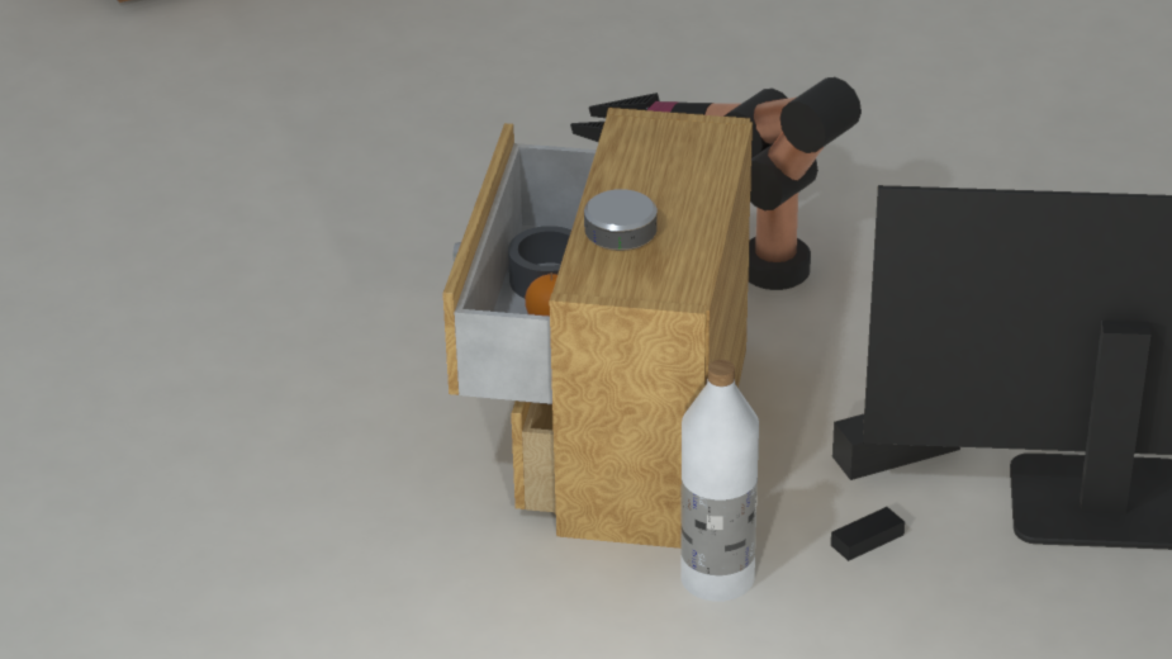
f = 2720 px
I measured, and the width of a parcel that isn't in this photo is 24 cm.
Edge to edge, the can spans 8 cm.
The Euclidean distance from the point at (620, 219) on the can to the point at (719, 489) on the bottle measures 34 cm.
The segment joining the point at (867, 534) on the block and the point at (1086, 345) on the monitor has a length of 35 cm.
